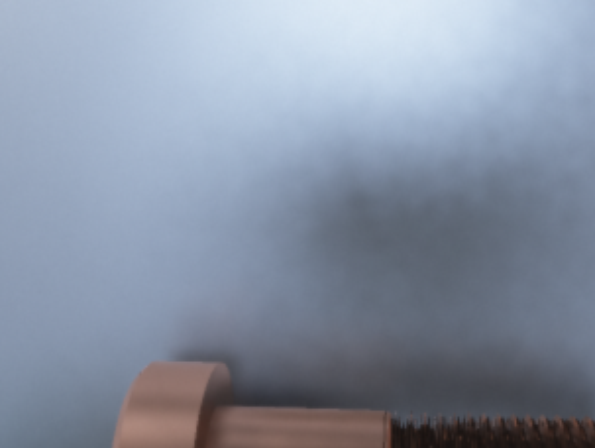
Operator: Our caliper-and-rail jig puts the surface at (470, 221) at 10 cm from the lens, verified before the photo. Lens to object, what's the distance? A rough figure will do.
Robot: 10 cm from the camera.
